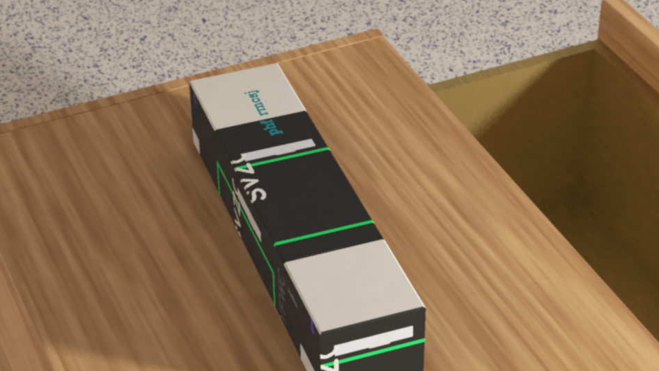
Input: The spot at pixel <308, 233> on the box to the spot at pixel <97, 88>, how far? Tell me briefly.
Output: Looks like 0.727 meters.
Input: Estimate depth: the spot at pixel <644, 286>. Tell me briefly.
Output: Maybe 0.93 meters.
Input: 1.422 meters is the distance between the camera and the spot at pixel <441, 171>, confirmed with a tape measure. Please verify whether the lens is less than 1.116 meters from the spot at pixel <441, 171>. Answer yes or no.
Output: no
